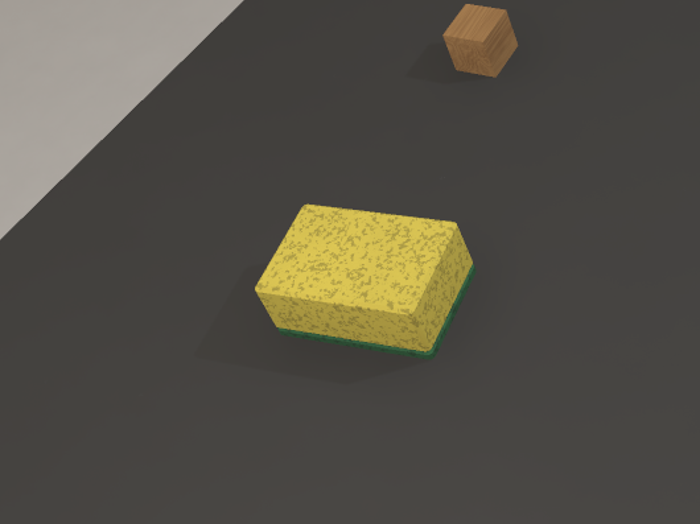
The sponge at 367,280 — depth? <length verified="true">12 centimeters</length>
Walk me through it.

Physical span = 12.0 cm (given)
Edges: (270, 262), (464, 294)
Apparent span = √((464 − 270)² + (294 − 262)²) = 197 px
Focal length ≈ 1580 px
Depth = focal length × physical span / apparent span = 1580 × 12.0 / 197 = 96.2 cm
